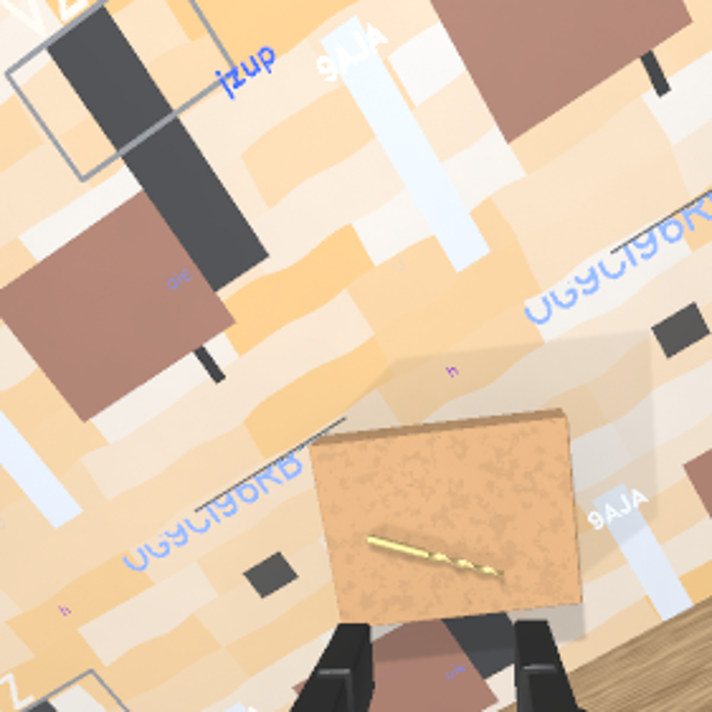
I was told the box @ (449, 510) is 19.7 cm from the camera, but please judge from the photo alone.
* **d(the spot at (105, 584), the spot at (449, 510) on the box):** 15.6 cm
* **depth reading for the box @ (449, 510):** 23.8 cm
